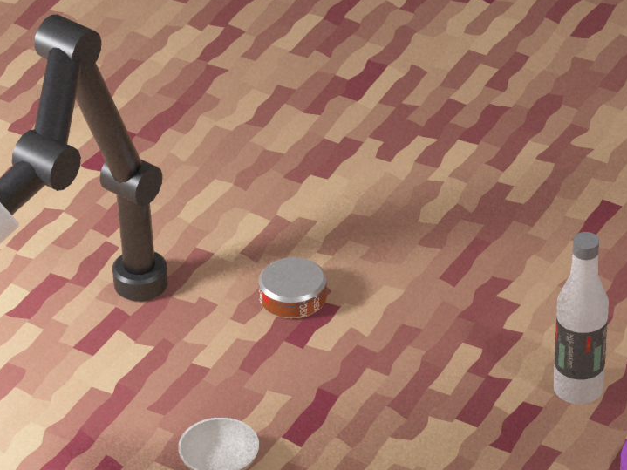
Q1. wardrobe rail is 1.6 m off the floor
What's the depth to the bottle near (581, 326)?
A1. Estimated at 3.09 m.

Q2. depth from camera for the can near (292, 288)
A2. Close to 3.29 m.

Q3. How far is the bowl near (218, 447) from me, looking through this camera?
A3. It's 3.12 m away.

